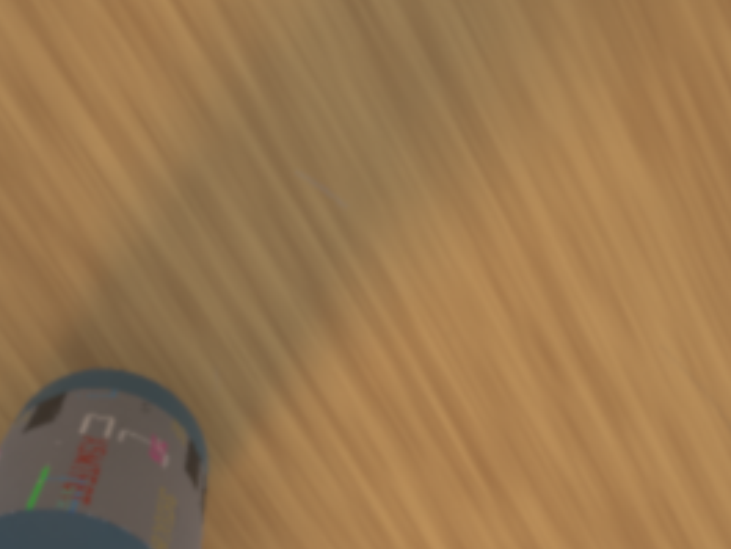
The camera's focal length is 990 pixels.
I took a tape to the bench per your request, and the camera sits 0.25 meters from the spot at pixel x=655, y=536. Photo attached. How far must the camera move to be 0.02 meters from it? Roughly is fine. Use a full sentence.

That comes to 0.23 meters.

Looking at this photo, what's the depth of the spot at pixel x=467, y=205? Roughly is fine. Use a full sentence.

The distance from the camera to the spot at pixel x=467, y=205 is 0.22 meters.

